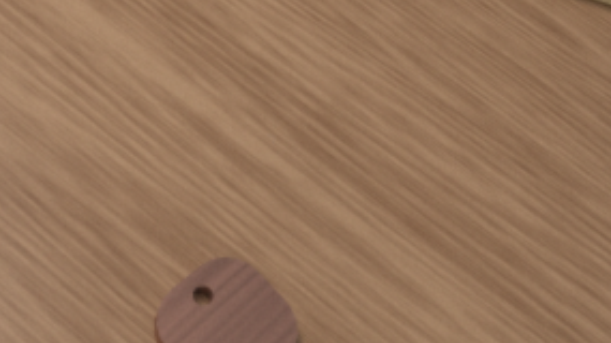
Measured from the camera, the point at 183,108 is 185 mm away.
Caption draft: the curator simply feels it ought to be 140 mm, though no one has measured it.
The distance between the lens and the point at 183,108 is 185 mm.
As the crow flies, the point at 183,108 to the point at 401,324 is 67 mm.
